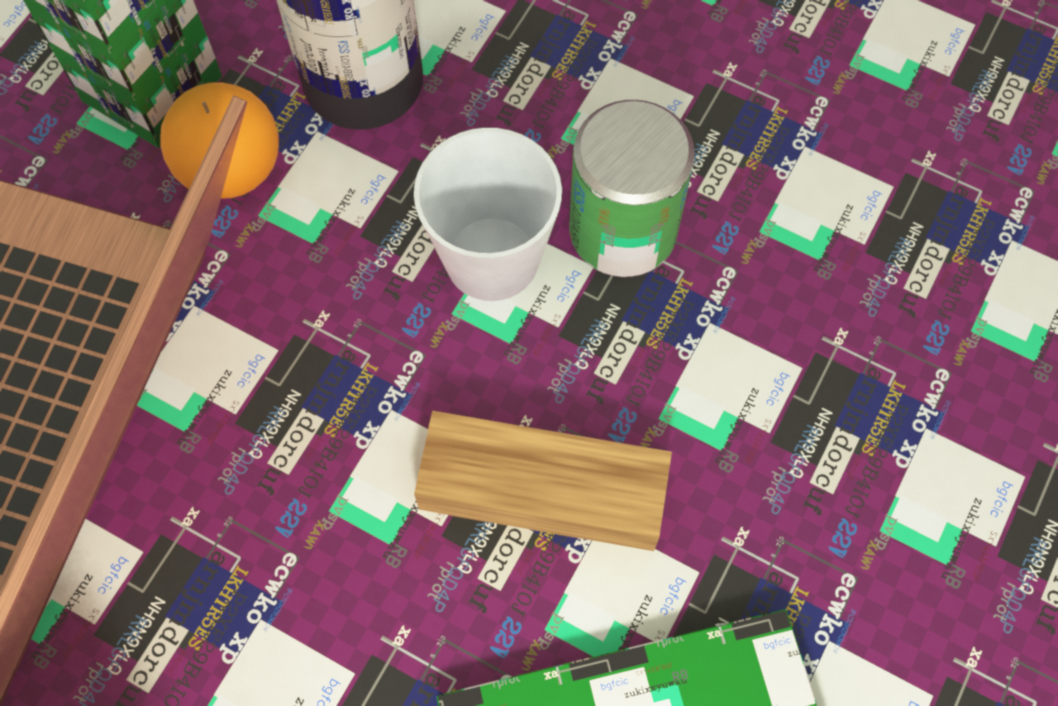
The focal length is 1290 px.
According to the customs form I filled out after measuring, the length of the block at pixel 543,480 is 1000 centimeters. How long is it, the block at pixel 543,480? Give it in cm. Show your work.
1000 centimeters can't be right, so I'll go by the picture.
Depth ≈ 78.7 cm
Edges: (421, 459), (664, 501)
Size in pixels = √((664 - 421)² + (501 - 459)²) = 247 px
Real size = depth · size in pixels / focal length = 78.7 · 247 / 1290 = 15.1 cm
